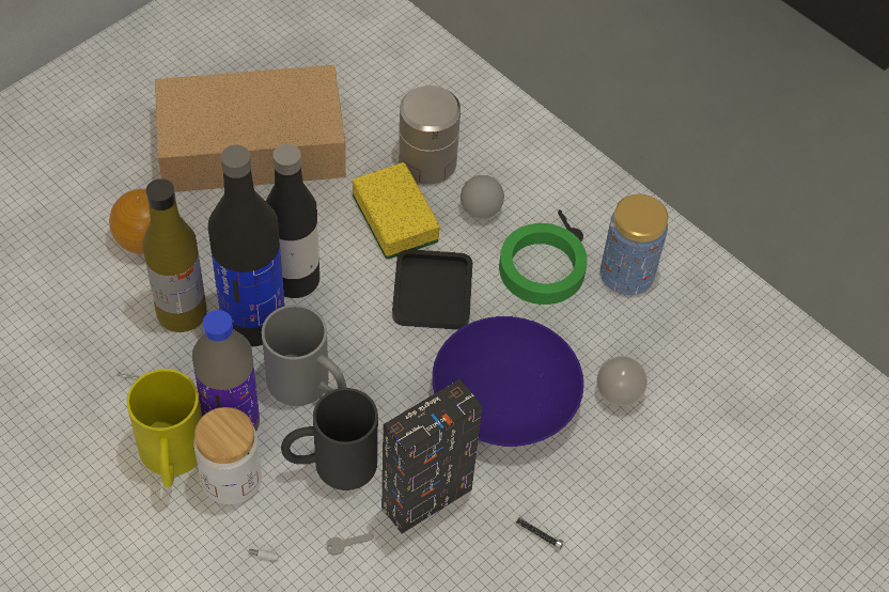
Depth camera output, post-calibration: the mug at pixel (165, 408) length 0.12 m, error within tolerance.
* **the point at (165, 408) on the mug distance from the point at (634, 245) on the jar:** 0.56 m
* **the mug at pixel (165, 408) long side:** 0.12 m
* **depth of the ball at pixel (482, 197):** 1.85 m
